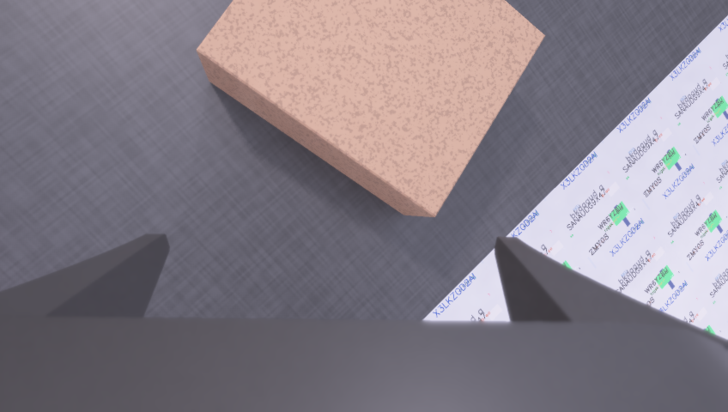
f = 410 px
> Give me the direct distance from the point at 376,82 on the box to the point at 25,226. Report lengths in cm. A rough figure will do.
18
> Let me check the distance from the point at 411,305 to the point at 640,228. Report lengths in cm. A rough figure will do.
104
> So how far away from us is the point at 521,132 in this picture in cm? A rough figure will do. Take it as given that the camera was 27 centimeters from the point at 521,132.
27
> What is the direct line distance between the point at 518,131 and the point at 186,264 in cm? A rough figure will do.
22
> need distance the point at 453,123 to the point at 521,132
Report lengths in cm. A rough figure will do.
9
